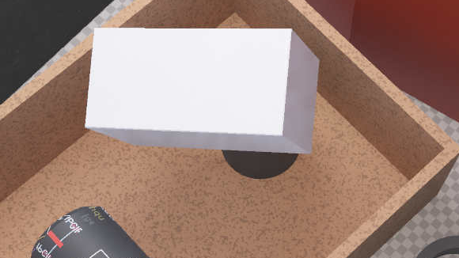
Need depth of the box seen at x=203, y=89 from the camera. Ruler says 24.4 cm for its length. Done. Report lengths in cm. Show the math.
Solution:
True size = 24.4 cm, as given
Opposite edges: (89, 81), (316, 92)
Size in pixels = √((316 - 89)² + (92 - 81)²) = 227 px
Focal length ≈ 780 px
Distance from the camera = focal length × true size / size in pixels = 780 × 24.4 / 227 = 83.8 cm
